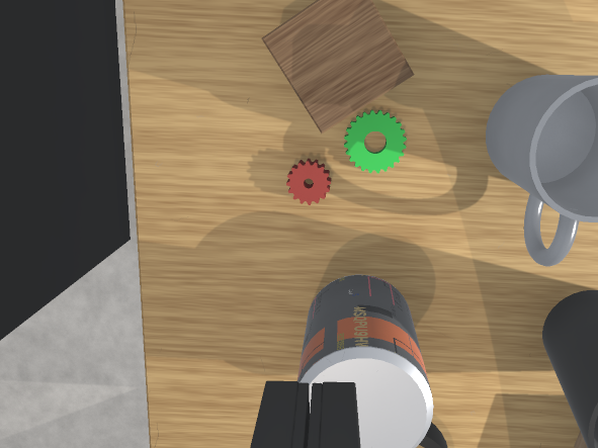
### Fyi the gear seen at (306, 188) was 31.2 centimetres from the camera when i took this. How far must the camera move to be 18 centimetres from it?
13.2 centimetres

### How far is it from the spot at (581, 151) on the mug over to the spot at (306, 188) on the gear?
16 centimetres

